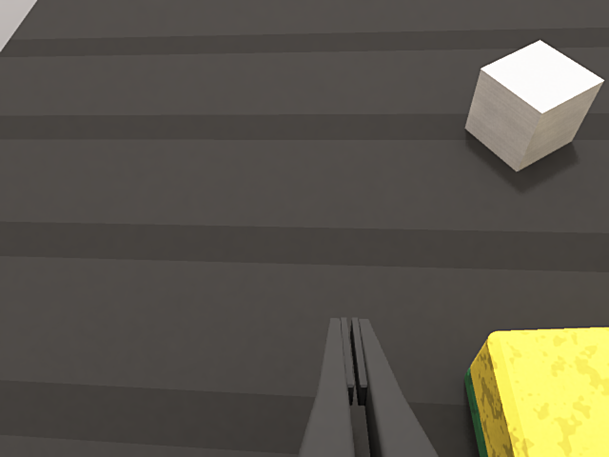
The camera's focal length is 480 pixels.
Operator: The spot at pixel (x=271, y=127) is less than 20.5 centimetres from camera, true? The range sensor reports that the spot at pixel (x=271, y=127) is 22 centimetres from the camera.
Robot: No.
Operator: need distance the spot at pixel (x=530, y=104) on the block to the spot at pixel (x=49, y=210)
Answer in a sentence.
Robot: I get 19.3 centimetres.
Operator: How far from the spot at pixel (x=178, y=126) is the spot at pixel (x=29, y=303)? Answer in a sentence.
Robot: I get 9.9 centimetres.
